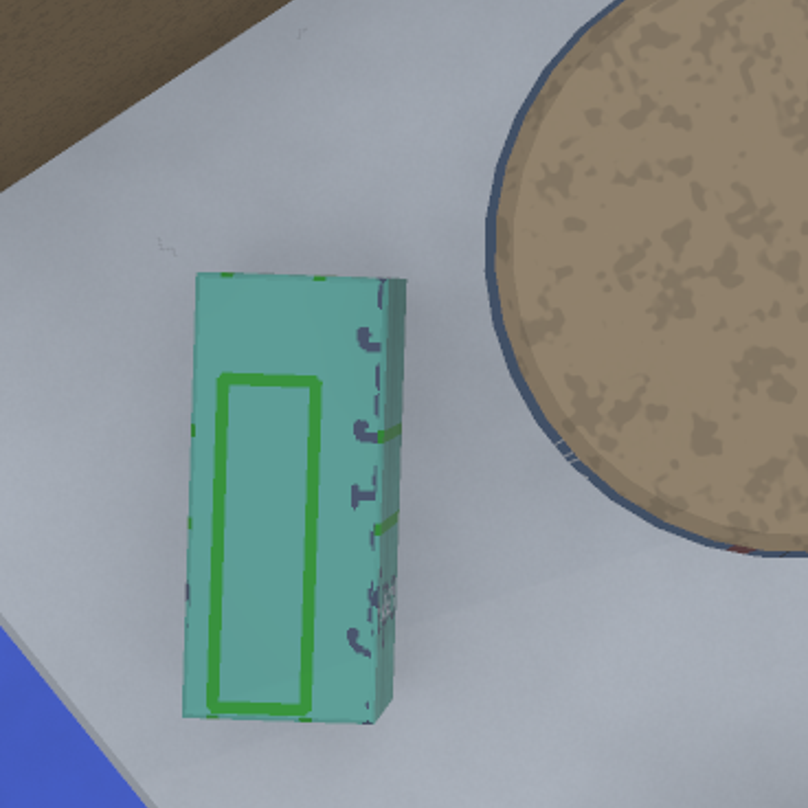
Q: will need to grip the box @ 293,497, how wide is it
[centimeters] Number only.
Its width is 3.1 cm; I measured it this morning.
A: 3.1
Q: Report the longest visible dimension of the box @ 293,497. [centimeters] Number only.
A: 6.5
